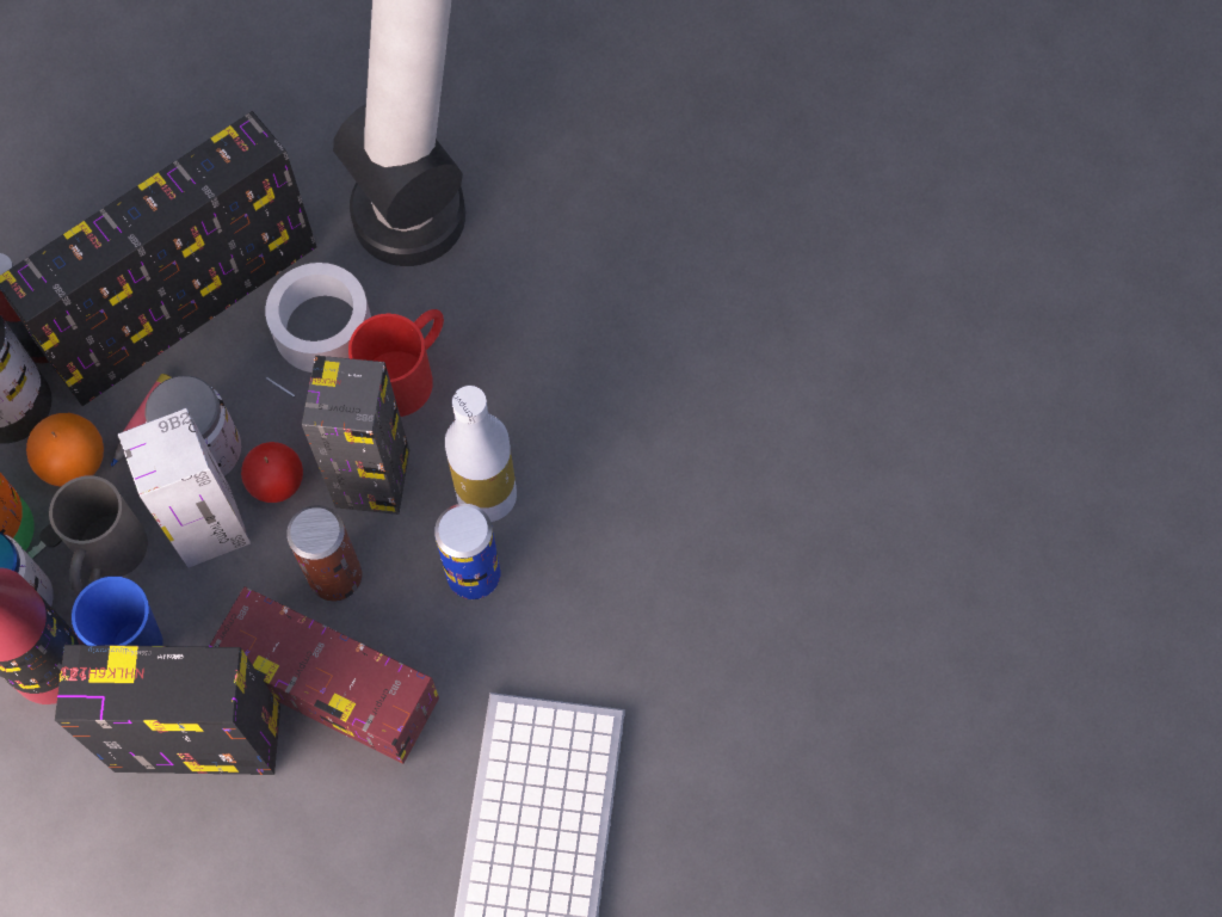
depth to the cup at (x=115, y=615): 5.9 feet
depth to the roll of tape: 6.4 feet
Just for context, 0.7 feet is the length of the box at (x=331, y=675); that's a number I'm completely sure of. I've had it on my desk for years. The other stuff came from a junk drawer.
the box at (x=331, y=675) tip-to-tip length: 0.7 feet
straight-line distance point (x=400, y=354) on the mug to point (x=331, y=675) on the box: 1.2 feet
